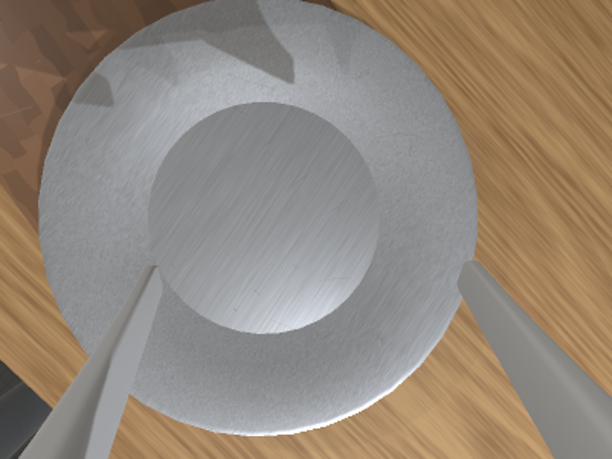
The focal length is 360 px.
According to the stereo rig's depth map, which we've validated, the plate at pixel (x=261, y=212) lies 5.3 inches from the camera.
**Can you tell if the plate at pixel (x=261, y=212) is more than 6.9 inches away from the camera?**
no

